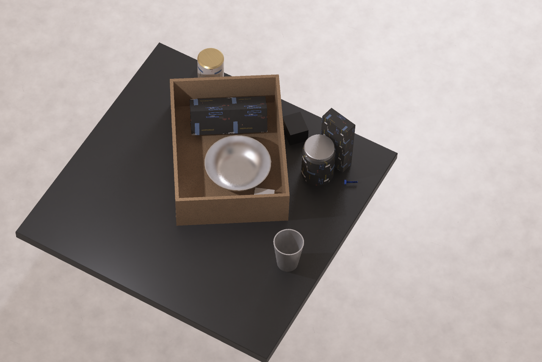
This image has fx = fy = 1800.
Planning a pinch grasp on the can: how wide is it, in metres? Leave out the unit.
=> 0.07
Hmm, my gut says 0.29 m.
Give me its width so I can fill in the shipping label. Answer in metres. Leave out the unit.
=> 0.07
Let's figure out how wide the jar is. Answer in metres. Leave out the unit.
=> 0.09
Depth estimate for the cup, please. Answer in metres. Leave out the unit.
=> 4.75
